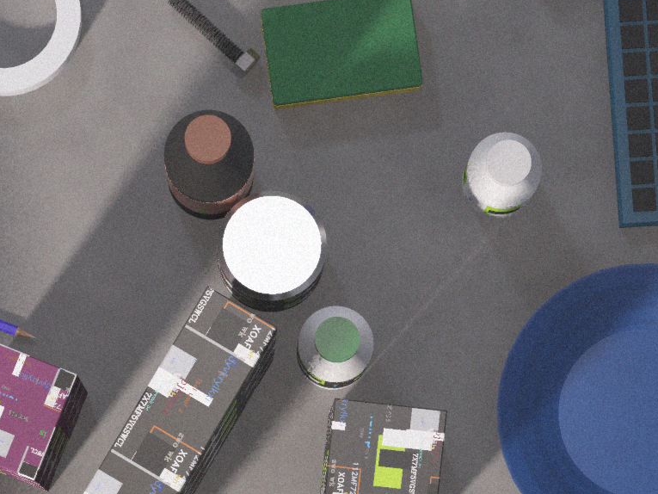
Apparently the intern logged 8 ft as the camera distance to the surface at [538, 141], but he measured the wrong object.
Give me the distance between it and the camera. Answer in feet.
9.9 ft
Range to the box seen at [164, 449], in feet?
8.8 ft
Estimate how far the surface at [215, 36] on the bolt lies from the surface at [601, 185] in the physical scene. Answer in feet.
0.9 ft
